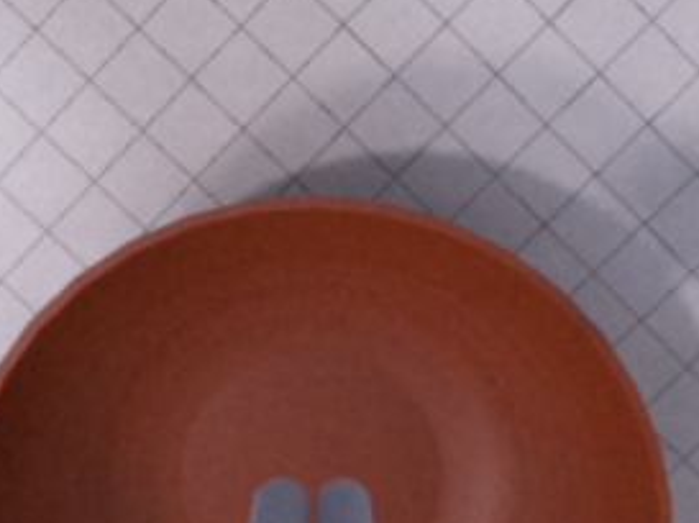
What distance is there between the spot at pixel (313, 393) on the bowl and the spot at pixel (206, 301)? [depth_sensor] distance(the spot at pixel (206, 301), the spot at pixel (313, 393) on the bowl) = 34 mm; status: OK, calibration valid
34 mm
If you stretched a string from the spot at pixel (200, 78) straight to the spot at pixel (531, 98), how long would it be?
around 72 mm
